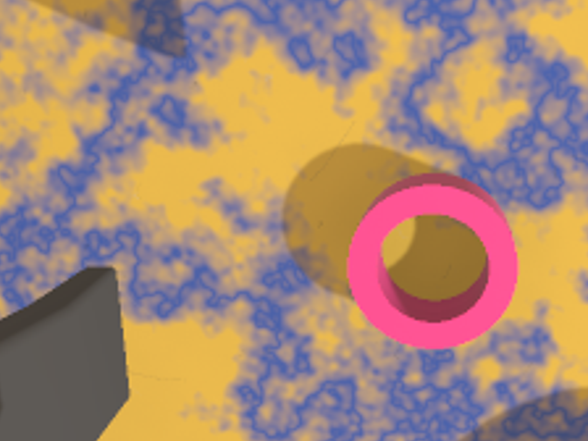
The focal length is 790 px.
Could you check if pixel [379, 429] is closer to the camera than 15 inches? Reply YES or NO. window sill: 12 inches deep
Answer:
YES
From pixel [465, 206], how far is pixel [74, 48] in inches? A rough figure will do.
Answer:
~5 inches
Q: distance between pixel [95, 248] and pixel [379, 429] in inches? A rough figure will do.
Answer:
~4 inches
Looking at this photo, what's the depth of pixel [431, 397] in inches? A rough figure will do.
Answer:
~10 inches
